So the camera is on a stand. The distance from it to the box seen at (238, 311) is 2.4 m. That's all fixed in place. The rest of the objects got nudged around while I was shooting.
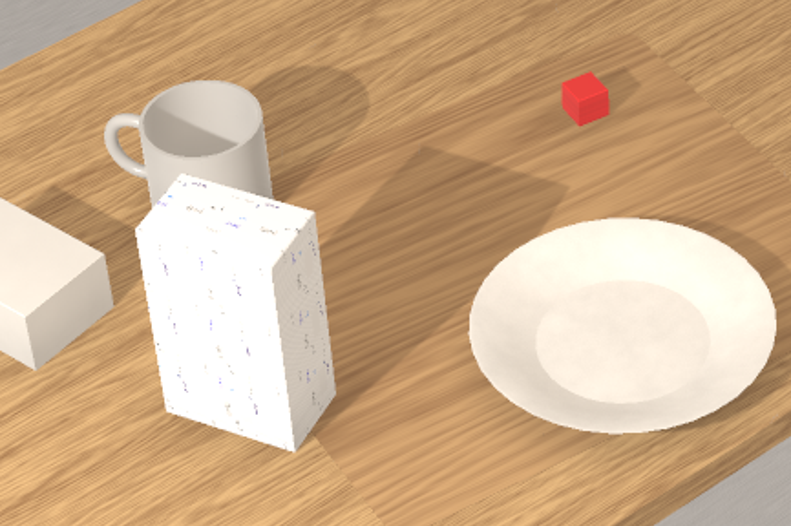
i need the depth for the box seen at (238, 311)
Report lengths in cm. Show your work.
Distance from the camera = 240.0 cm (given)
No estimate is needed, so the answer is 240.0 cm.
